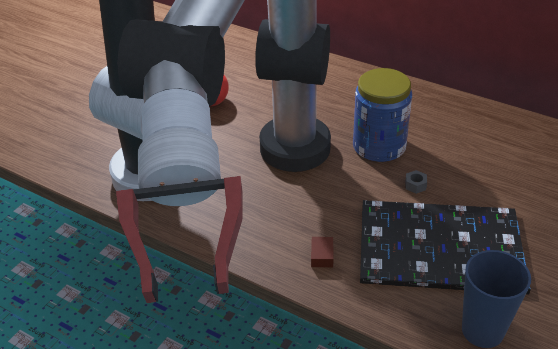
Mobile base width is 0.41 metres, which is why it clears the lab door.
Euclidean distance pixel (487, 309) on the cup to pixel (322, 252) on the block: 0.254 metres
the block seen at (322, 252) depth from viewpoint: 1.018 metres
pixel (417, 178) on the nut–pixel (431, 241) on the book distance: 0.14 metres
